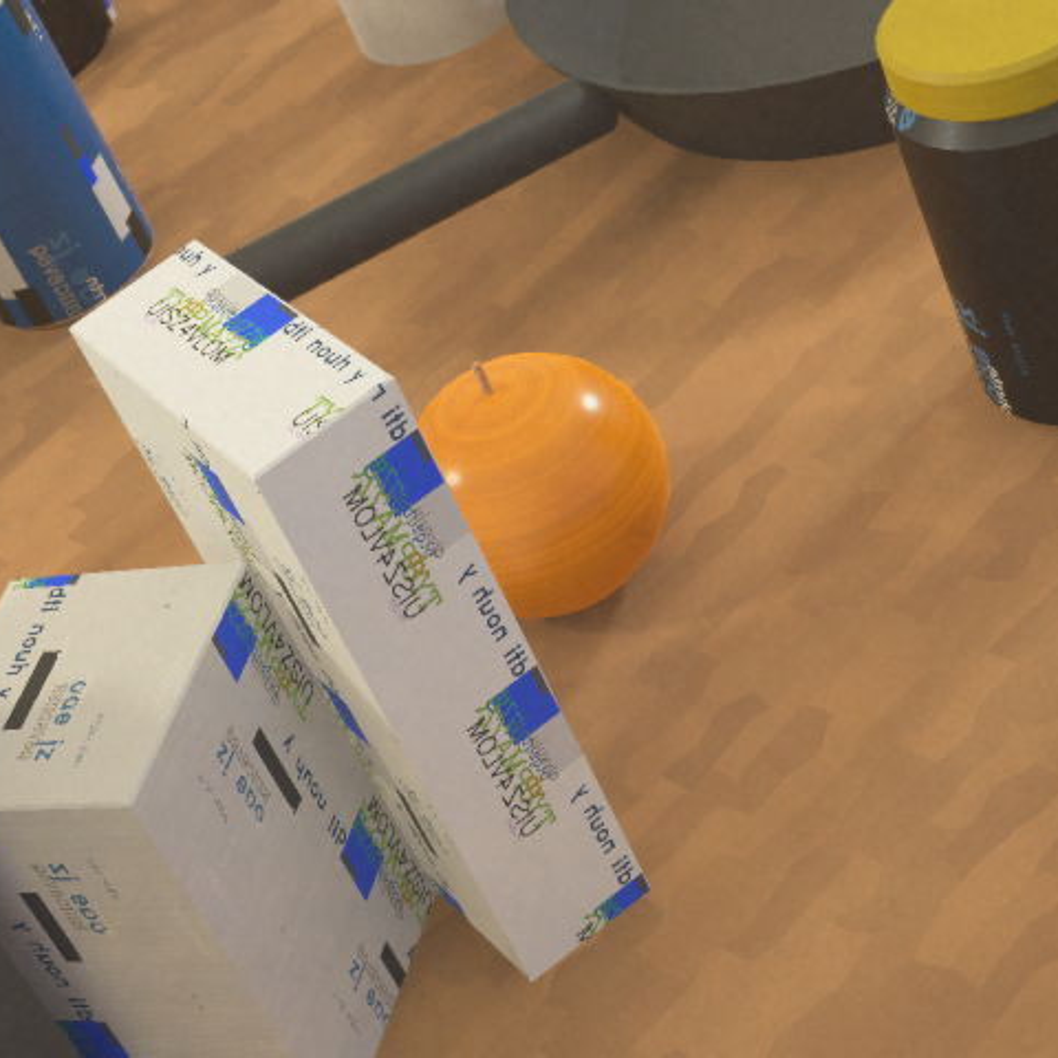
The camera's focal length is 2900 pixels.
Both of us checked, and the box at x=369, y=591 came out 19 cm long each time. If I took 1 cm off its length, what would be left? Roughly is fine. 18 cm.
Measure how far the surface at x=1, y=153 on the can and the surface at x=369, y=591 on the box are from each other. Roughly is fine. 39 cm.
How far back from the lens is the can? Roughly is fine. 97 cm.
